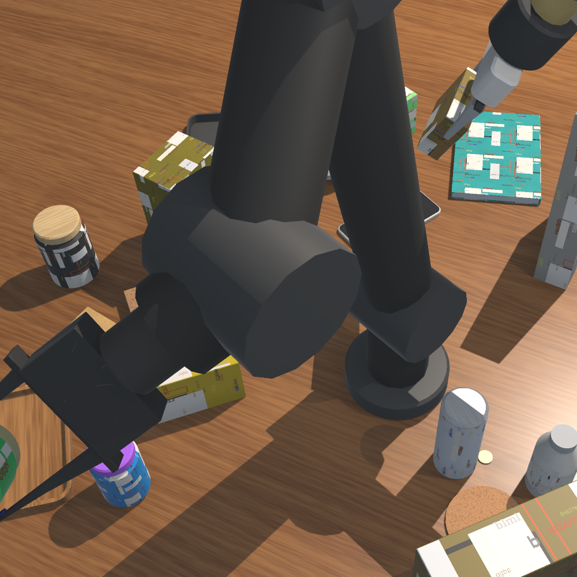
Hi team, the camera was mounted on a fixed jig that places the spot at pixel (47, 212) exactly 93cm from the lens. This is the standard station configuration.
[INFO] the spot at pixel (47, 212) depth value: 93cm
